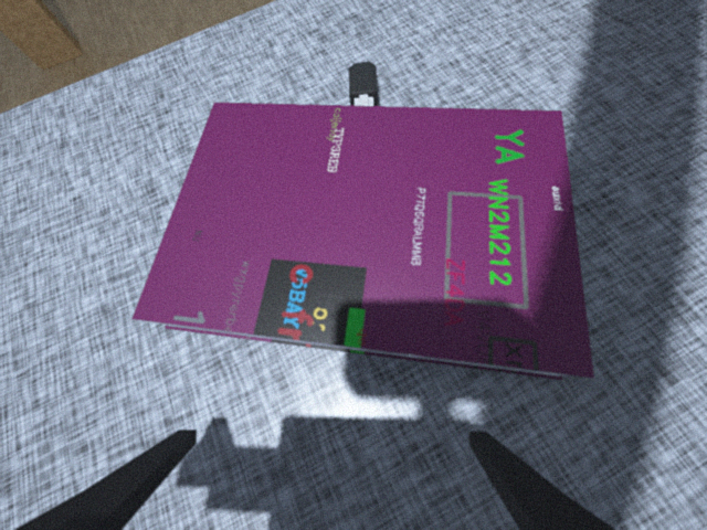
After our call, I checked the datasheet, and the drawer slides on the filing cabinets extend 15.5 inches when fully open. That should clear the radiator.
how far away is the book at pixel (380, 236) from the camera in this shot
5.9 inches.
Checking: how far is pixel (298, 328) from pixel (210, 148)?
4.6 inches.
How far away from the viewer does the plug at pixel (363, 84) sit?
7.9 inches.
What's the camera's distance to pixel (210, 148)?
7.1 inches.
